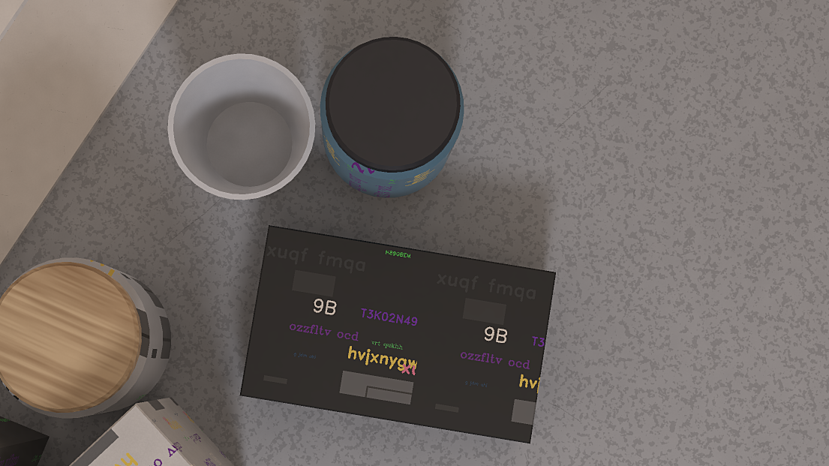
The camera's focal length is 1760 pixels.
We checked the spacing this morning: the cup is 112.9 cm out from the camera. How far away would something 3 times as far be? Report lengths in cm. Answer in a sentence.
It works out to 338.7 cm.
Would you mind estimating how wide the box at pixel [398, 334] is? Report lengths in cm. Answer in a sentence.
In reality, the box at pixel [398, 334] is 10.3 cm wide.
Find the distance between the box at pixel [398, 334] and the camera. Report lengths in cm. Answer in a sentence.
The z-distance from the camera to the box at pixel [398, 334] is 105.7 cm.
